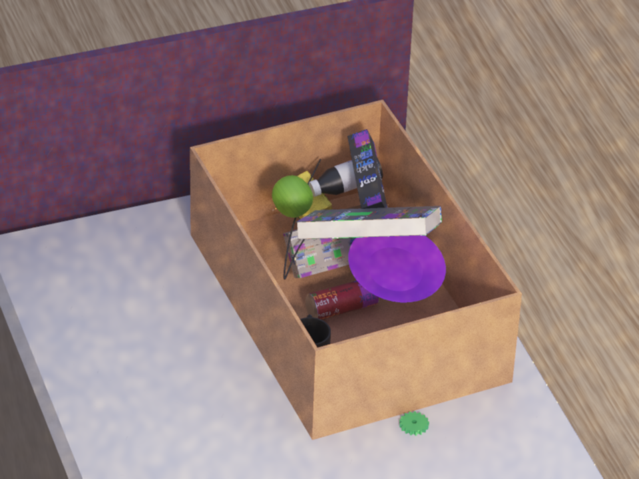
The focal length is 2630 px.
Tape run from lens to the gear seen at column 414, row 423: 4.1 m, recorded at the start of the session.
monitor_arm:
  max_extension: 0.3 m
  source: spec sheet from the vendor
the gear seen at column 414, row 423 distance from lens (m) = 4.1
